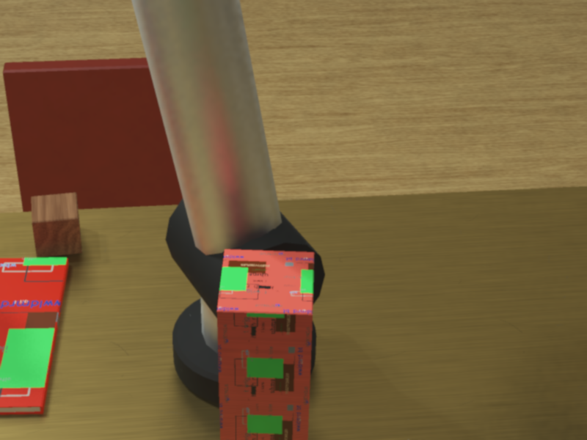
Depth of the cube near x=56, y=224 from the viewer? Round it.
47 inches
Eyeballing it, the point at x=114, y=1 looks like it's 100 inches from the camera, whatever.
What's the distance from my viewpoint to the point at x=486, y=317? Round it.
46 inches
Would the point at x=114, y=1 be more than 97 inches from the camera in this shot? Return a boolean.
True
